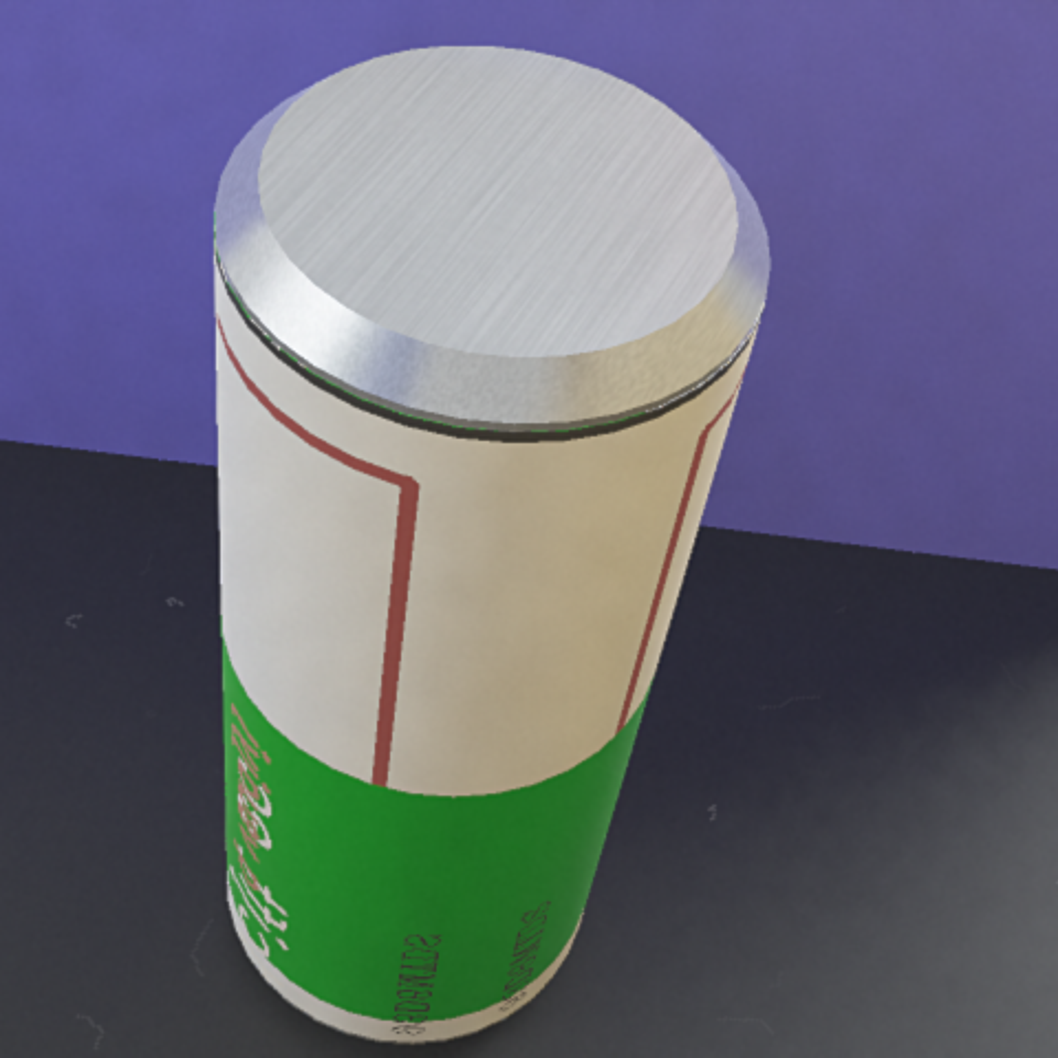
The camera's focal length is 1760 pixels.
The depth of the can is 16 centimeters.
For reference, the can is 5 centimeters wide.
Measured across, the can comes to 5 centimeters.
